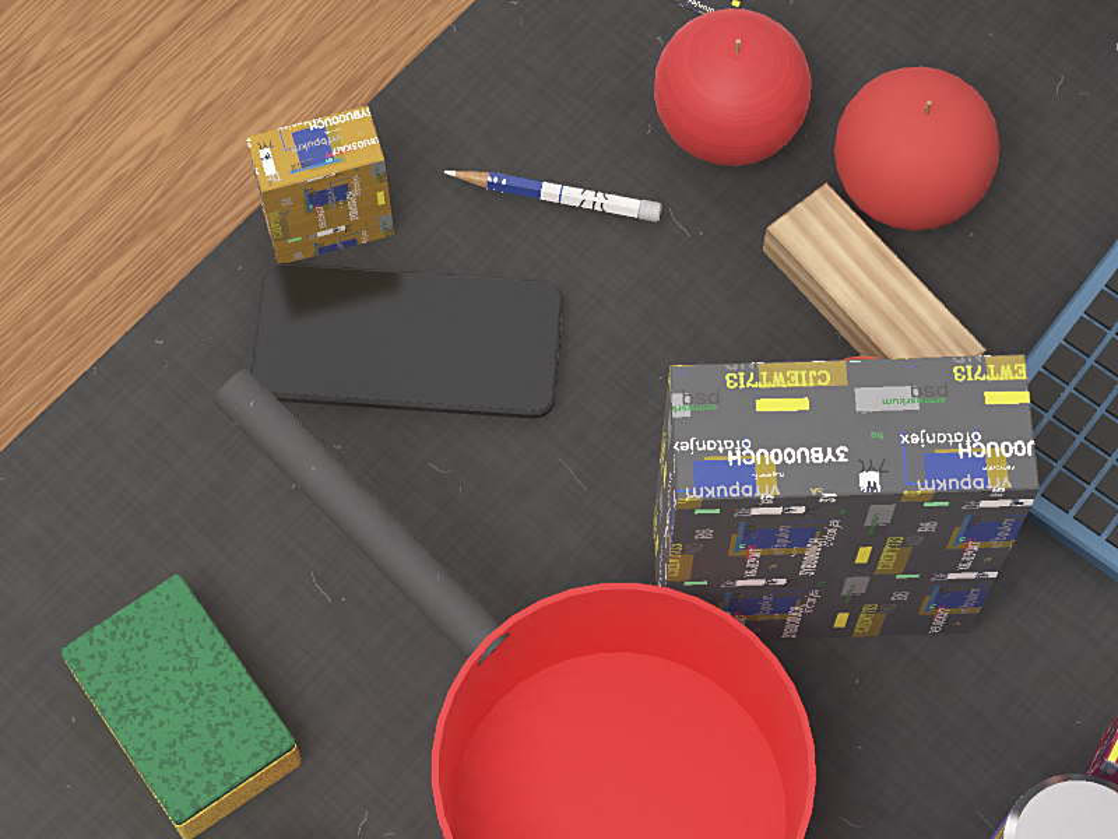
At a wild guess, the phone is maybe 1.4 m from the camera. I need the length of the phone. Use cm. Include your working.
Distance from the camera: about 133.1 cm
Edges: (256, 330), (557, 350)
Apparent size = sqrt((557 - 256)^2 + (350 - 330)^2) = 302 px
Focal length: about 2630 px
Physical size = distance from the camera * apparent size / focal length = 133.1 * 302 / 2630 = 15.3 cm
